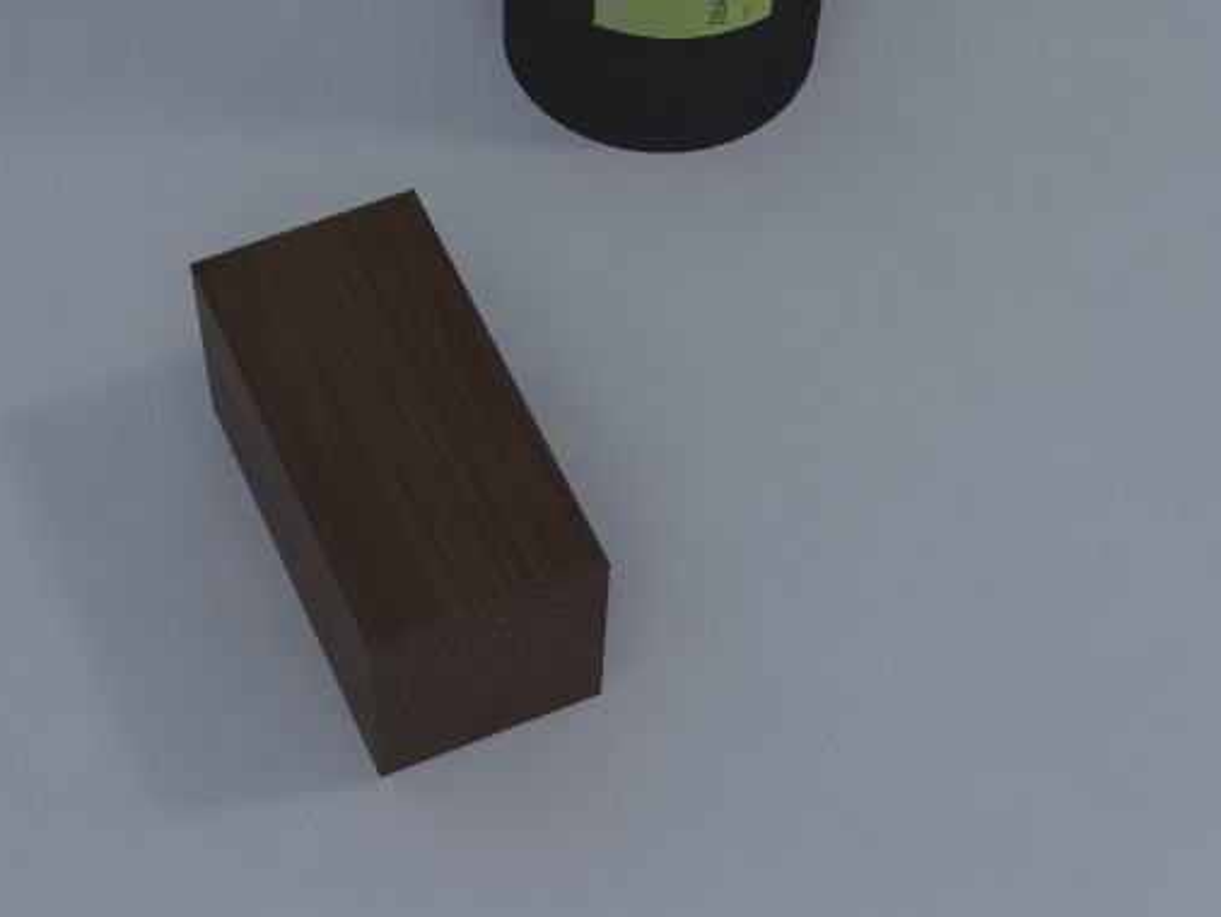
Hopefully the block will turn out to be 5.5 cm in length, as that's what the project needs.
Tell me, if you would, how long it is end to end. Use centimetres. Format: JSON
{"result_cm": 11.1}
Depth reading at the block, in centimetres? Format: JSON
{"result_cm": 52.7}
